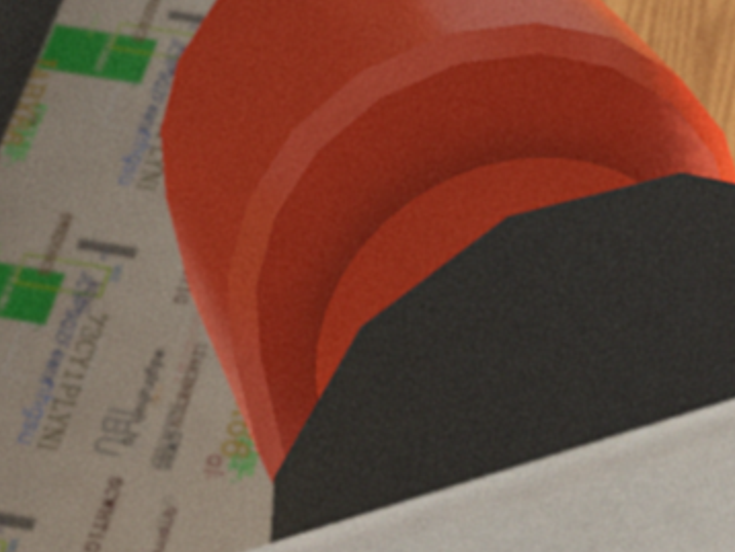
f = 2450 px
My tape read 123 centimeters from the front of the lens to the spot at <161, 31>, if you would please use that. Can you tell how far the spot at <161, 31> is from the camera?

123 centimeters

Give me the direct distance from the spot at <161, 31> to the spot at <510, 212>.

105 centimeters

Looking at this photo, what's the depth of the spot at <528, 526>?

12 centimeters

